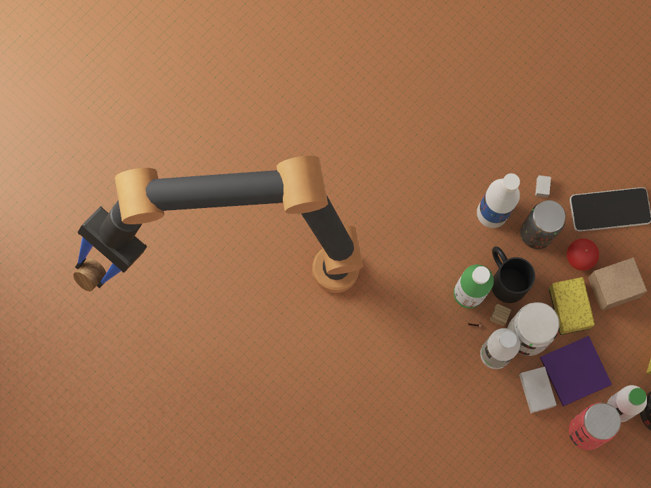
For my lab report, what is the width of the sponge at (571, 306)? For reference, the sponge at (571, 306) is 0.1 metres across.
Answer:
0.1 metres.
